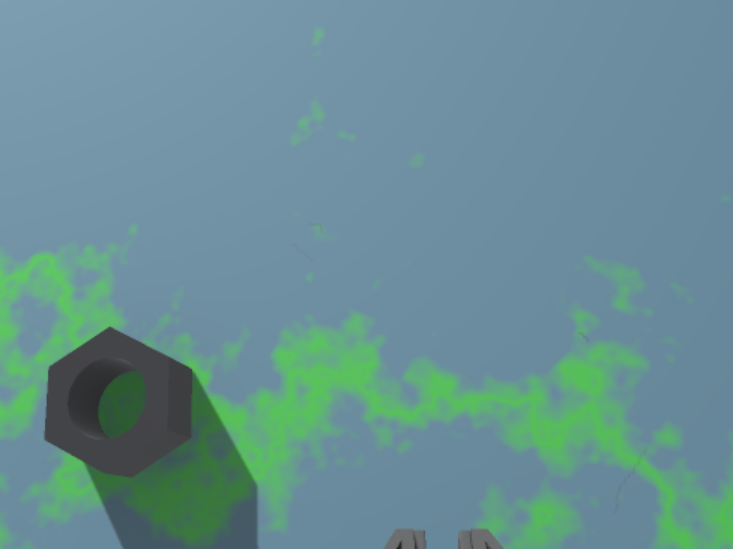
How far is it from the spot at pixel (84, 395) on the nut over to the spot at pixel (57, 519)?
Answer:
1 in.
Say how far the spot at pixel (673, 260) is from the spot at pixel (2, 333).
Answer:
6 in.
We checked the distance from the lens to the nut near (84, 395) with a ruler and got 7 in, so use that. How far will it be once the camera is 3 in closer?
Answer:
4 in.
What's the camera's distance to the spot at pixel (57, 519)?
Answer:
7 in.
